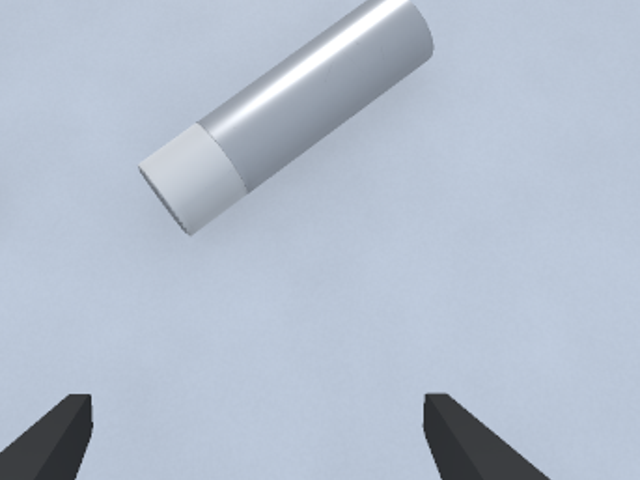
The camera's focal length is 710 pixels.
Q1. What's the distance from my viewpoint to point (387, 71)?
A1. 14.6 cm

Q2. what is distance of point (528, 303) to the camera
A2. 14.9 cm

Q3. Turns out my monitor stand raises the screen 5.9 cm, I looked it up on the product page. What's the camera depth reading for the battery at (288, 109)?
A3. 13.9 cm

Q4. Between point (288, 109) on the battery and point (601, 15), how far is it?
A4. 7.9 cm

